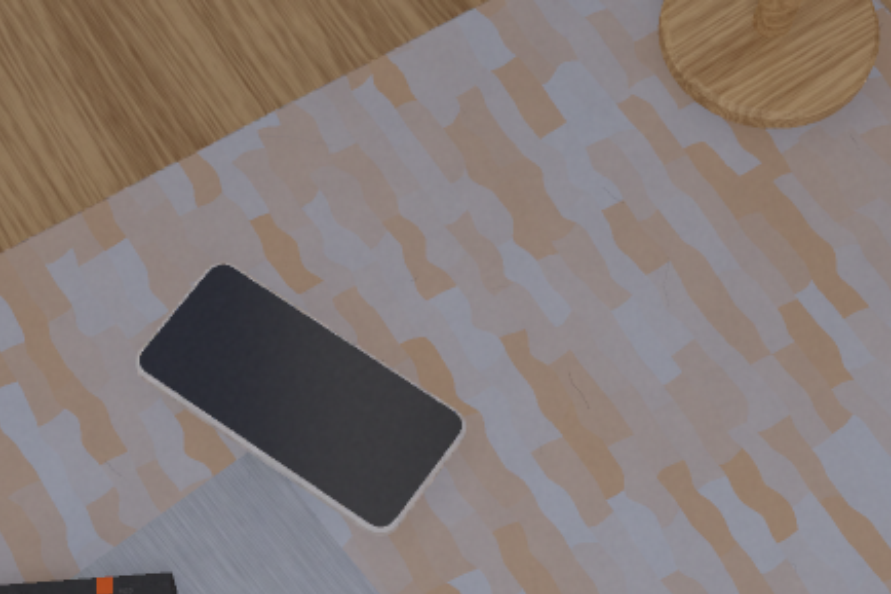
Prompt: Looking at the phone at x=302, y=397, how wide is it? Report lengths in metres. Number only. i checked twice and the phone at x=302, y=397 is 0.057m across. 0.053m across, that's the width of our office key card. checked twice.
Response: 0.057

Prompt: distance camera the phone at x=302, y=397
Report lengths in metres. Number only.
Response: 0.645

